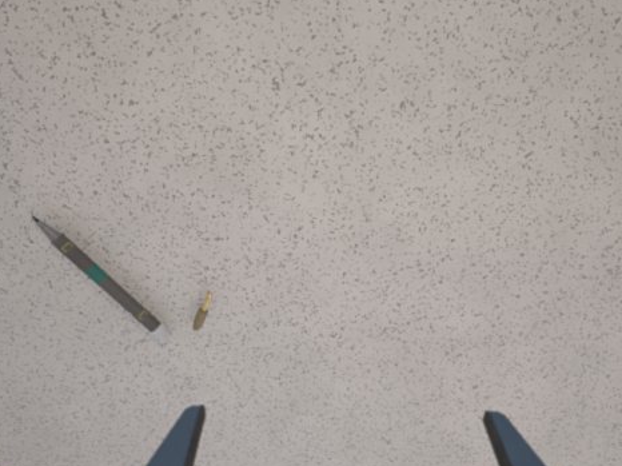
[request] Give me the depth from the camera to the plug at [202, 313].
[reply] 375mm
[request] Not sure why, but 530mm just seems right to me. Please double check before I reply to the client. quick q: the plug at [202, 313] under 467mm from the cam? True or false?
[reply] true
